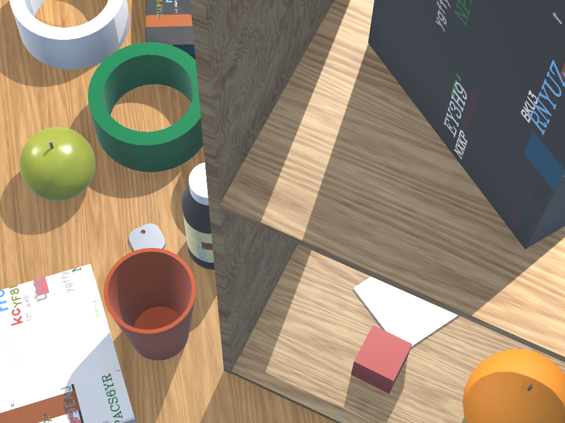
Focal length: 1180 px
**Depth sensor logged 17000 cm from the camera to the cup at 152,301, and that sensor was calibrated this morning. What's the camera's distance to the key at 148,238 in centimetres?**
That's 99.1 cm.

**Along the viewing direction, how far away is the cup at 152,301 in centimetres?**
Roughly 95.4 cm. The 17000 cm figure must have the wrong number or unit.

